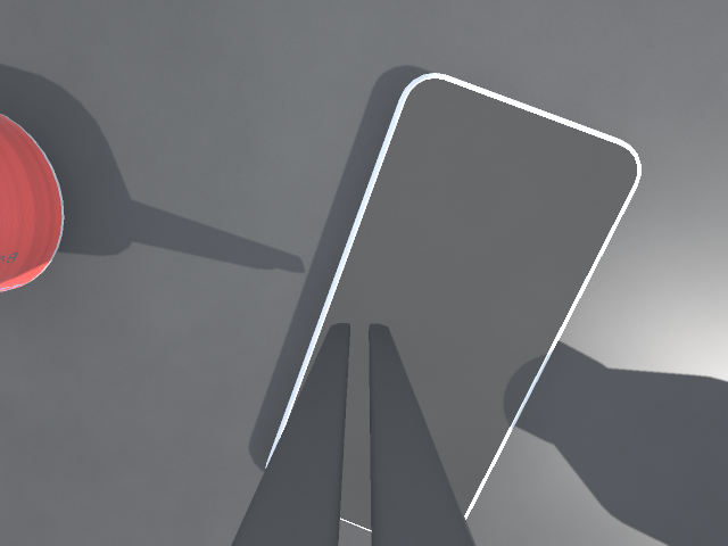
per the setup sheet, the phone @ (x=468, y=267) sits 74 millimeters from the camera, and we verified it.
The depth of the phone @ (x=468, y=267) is 74 millimeters.
